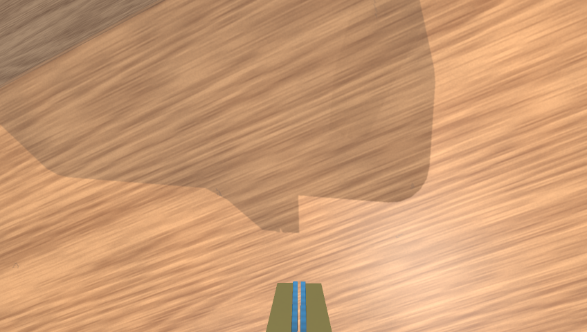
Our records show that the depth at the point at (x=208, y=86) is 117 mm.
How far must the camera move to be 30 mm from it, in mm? 87
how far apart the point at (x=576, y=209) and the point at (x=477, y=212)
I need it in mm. 29
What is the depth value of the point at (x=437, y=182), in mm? 117
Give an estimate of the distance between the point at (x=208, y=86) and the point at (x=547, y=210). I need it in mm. 111
